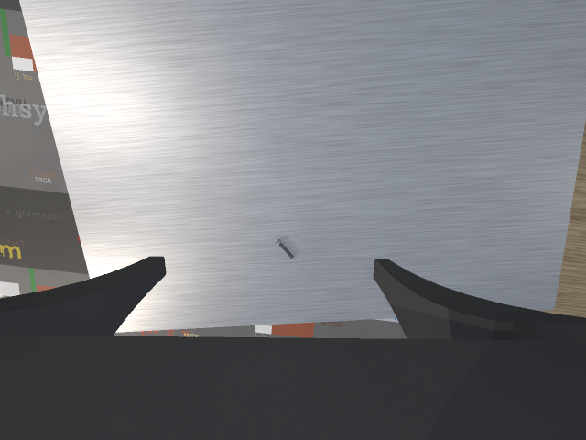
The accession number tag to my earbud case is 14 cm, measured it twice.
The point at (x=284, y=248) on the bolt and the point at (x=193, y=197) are 10.6 cm apart.
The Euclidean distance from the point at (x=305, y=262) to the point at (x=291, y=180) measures 8.8 cm.
